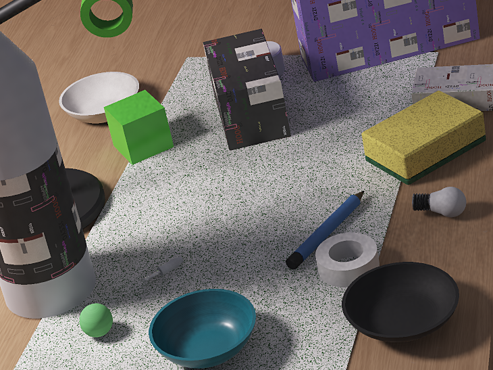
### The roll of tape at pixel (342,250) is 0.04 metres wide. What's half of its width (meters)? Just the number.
0.02

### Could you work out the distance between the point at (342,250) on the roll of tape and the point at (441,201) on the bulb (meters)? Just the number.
0.08

